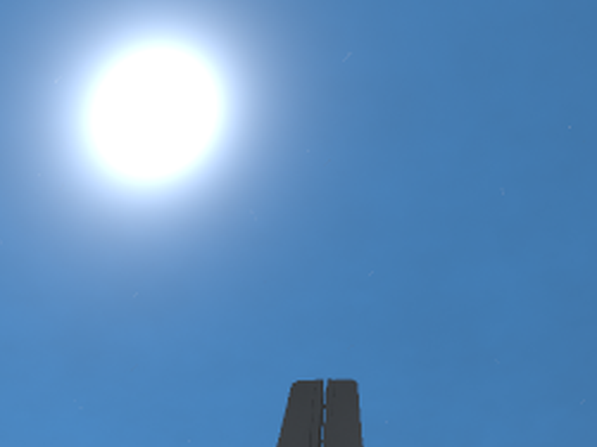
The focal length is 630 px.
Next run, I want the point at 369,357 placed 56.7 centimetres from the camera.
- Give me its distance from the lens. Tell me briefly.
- The depth is 48.8 centimetres.
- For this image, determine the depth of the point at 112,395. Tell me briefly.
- That's 52.2 centimetres.
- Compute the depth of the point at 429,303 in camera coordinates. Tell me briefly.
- The depth is 45.2 centimetres.
